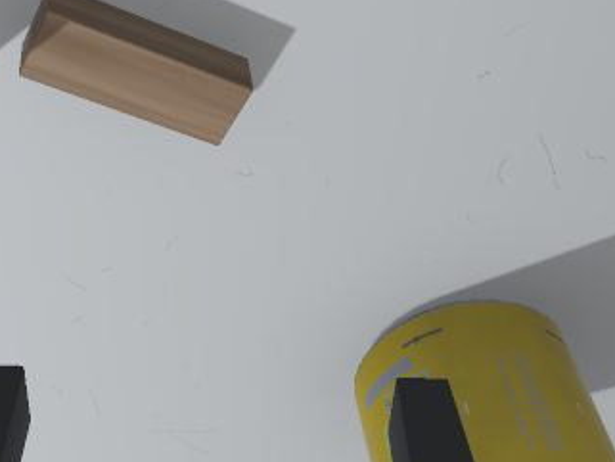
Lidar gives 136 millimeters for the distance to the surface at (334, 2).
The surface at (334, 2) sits 136 millimeters from the camera.
